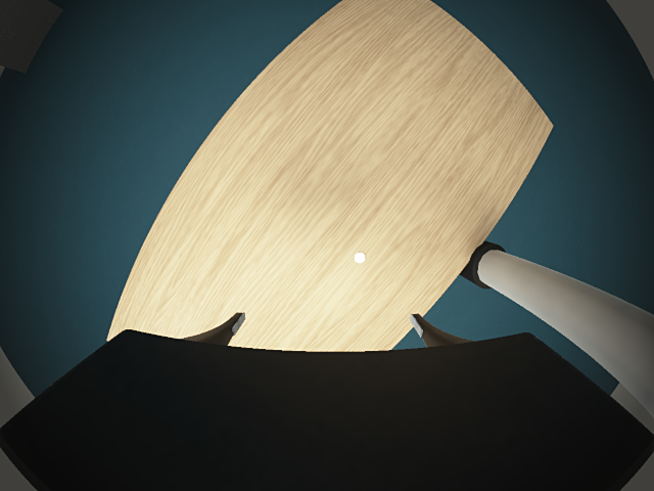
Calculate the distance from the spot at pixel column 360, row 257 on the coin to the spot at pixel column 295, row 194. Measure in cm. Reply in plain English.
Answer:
Roughly 15 cm in a straight line.
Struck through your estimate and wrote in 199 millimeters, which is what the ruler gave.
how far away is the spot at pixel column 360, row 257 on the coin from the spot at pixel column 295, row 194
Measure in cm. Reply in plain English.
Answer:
19.9 cm
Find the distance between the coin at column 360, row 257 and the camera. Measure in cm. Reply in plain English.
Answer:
57.7 cm.
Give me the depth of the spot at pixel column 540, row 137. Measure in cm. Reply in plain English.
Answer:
52.7 cm.
